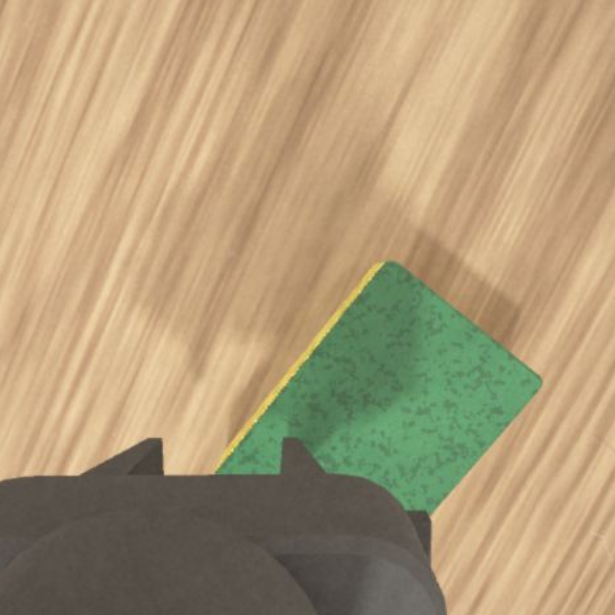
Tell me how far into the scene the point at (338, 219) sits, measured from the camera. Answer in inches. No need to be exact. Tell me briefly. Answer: Approximately 8 inches.
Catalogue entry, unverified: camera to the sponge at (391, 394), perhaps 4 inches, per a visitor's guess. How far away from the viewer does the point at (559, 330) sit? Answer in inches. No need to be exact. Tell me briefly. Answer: Roughly 8 inches from the viewpoint.
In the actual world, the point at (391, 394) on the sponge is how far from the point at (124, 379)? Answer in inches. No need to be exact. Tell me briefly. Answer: ~4 inches
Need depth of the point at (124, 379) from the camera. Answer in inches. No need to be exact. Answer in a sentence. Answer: The depth is 8 inches.
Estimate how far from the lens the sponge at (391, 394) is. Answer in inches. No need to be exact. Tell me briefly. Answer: Around 7 inches.
